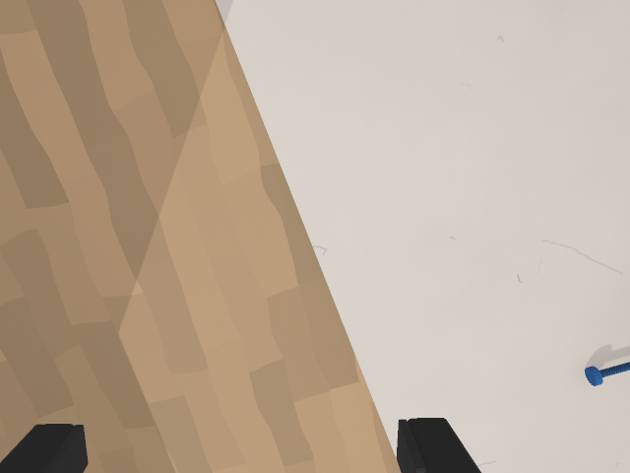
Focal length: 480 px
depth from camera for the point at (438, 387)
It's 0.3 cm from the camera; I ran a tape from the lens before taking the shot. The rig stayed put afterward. I think there's been a mix-up: it looks like 19.3 cm, not 0.3 cm.
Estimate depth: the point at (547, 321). approximately 19 cm
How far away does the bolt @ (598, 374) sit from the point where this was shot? approximately 19 cm
